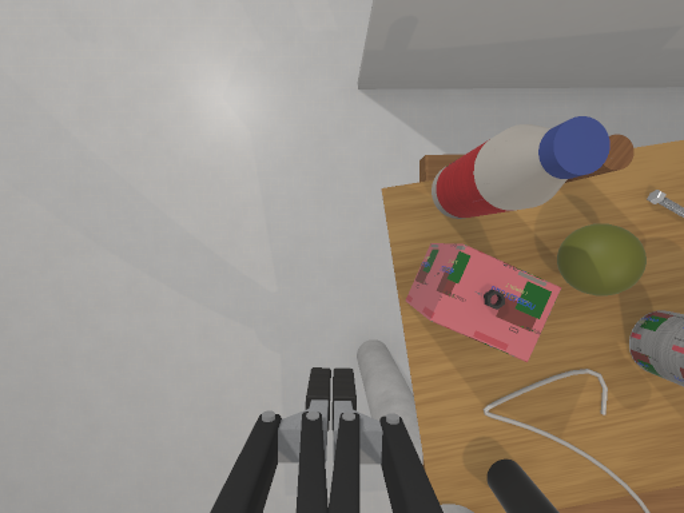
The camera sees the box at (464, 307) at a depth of 0.27 m.
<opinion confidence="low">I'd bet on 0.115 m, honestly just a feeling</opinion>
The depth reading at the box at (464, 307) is 0.27 m.
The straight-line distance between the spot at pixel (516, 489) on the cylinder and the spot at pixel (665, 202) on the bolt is 0.315 m.
